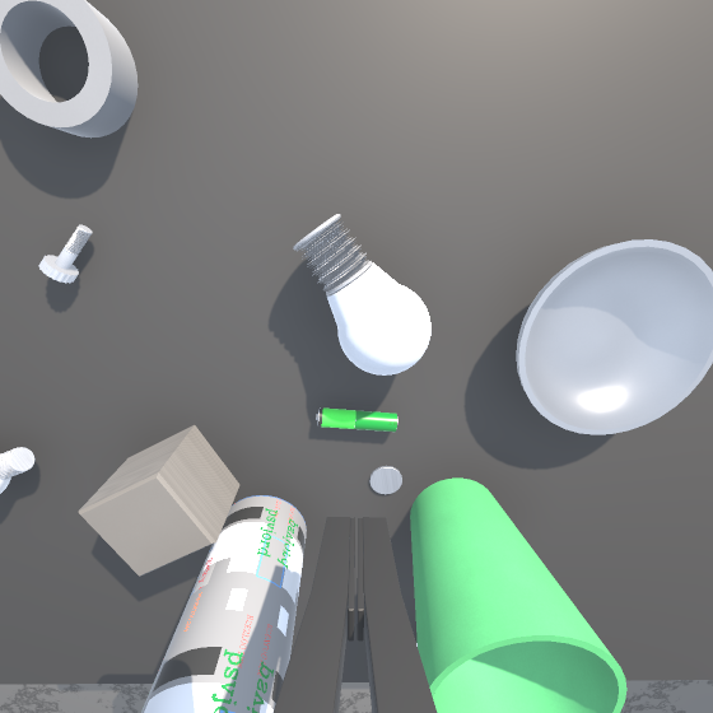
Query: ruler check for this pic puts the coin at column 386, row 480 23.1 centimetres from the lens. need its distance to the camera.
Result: 23.1 centimetres
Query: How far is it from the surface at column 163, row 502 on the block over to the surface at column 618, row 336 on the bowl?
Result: 24.4 centimetres
